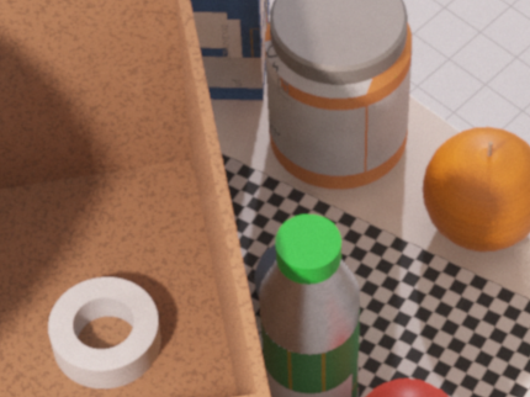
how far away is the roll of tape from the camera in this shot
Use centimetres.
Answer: 97.1 centimeters
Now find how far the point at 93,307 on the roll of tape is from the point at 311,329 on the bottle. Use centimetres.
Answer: 16.6 centimeters
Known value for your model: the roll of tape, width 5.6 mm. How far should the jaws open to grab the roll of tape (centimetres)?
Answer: 5.6 mm can't be right. It looks like about 5.6 centimeters.
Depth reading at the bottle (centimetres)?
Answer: 85.6 centimeters
